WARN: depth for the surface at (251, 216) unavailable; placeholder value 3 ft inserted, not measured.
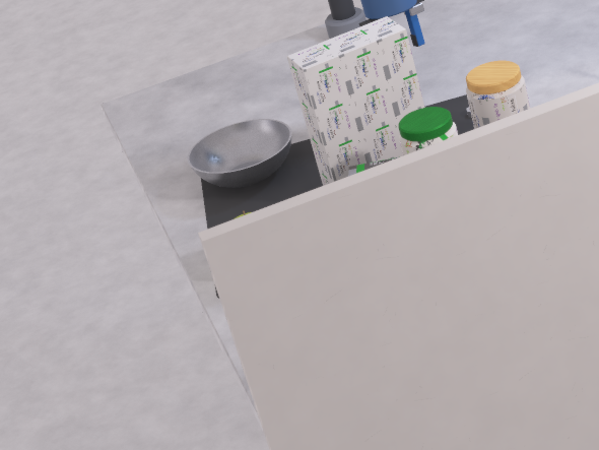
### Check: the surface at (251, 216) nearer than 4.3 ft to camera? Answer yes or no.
no

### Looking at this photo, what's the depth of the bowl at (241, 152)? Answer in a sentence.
The scene depth at the bowl at (241, 152) is 7.9 ft.

